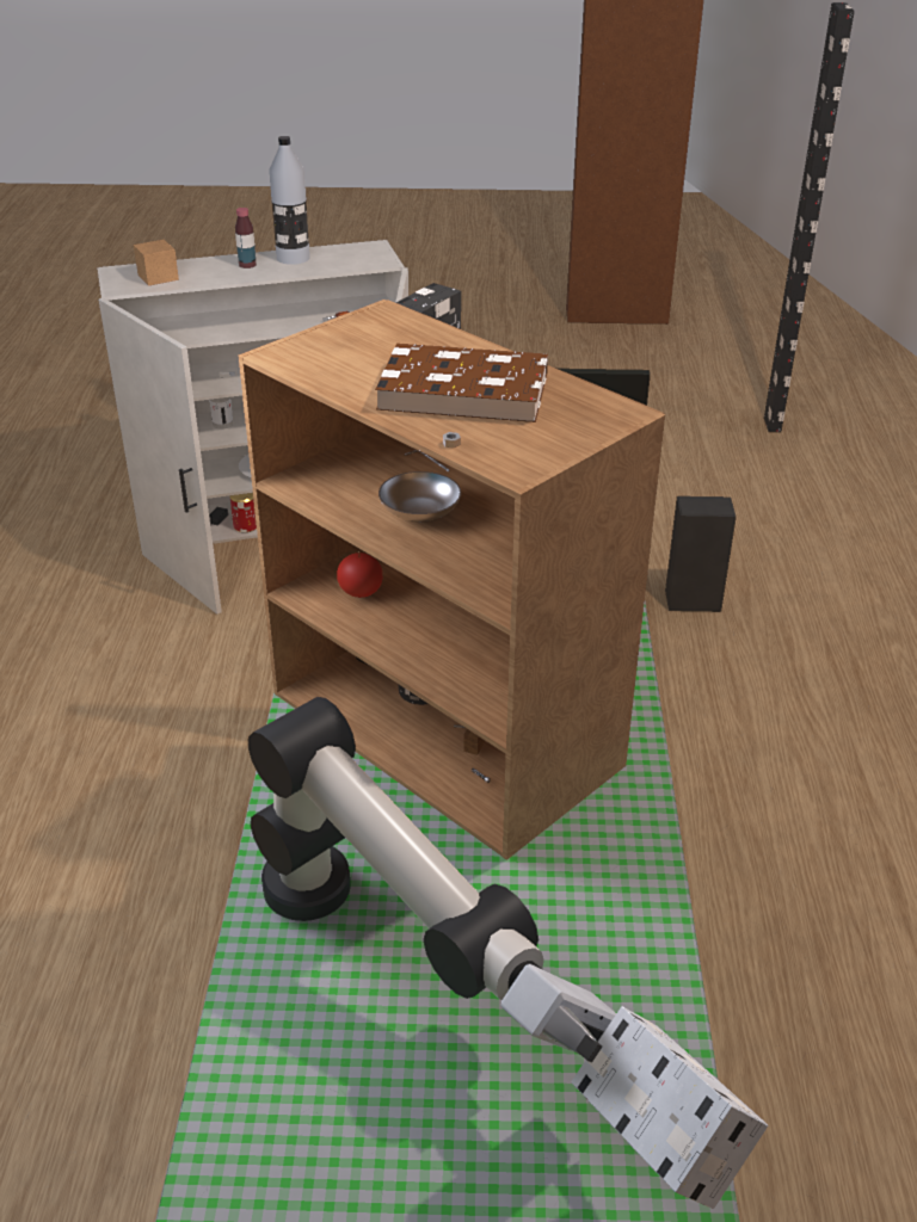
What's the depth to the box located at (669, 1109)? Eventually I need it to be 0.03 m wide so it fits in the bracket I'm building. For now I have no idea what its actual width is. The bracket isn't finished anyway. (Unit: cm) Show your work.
True span ≈ 9.9 cm
Edges: (633, 1146), (702, 1068)
Span in the image = √((702 − 633)² + (1146 − 1068)²) = 104 px
Focal length ≈ 1280 px
Distance = focal length × true span ÷ span in the image = 1280 × 9.9 ÷ 104 = 121.8 cm
